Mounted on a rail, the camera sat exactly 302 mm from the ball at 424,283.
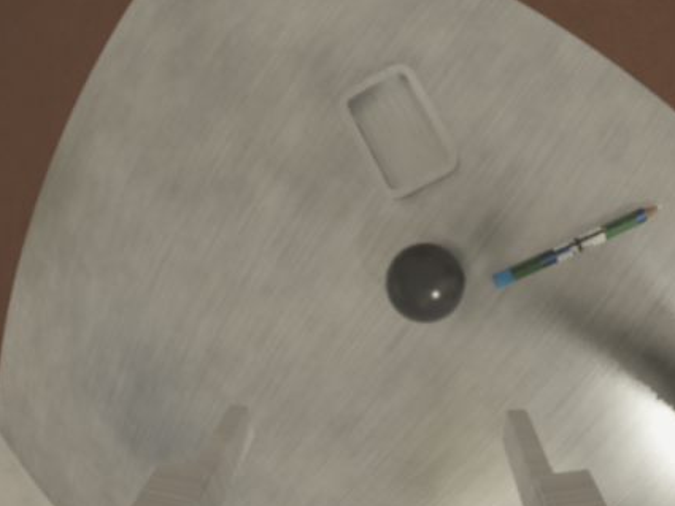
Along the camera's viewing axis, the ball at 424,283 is 302 mm out.
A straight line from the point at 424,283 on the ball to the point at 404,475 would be 208 mm long.
